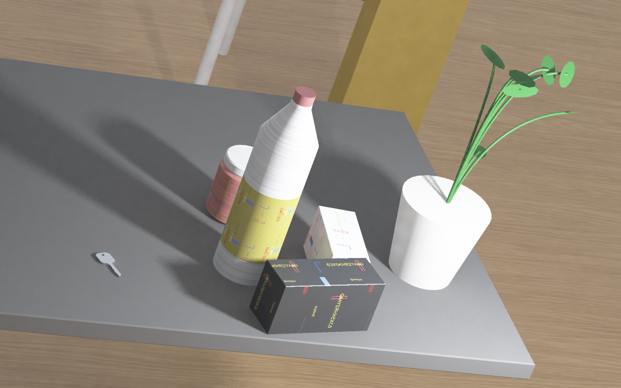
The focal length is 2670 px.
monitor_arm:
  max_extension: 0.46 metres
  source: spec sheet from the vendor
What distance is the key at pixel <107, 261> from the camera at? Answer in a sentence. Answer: It's about 3.82 metres away.
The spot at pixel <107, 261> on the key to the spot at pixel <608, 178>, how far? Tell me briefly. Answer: Roughly 2.47 metres.
